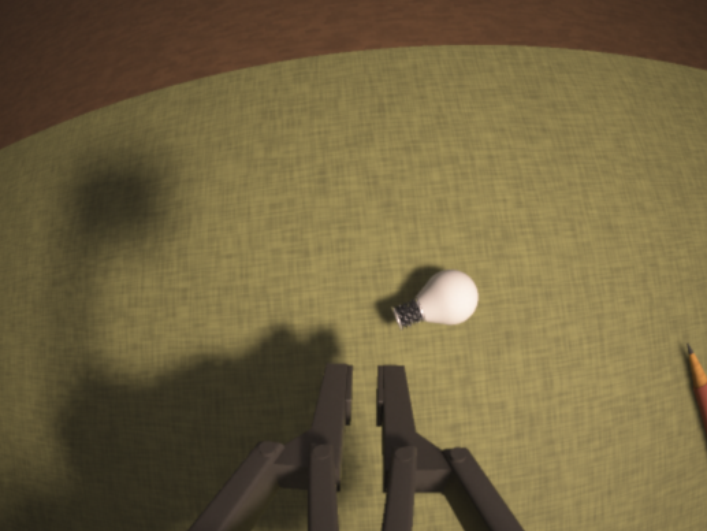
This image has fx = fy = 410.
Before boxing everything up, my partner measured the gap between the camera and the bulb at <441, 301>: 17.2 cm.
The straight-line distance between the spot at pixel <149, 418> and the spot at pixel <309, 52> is 113.1 cm.
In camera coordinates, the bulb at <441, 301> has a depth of 17.2 cm.
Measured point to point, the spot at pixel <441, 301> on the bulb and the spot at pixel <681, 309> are 15.1 cm apart.
